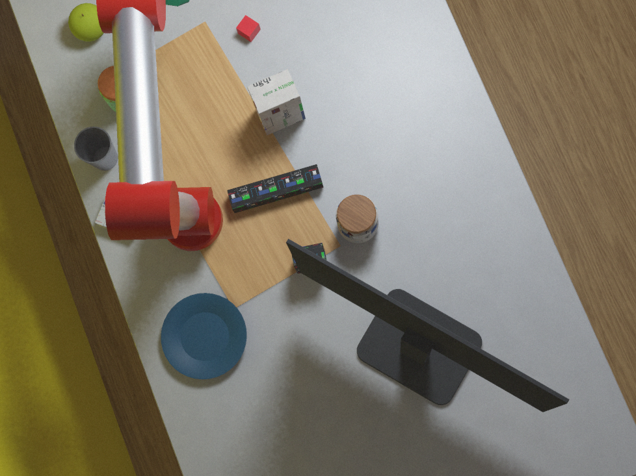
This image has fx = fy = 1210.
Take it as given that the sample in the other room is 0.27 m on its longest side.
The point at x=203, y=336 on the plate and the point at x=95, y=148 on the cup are 0.47 m apart.
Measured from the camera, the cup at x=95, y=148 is 2.6 m away.
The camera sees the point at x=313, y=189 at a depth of 2.56 m.
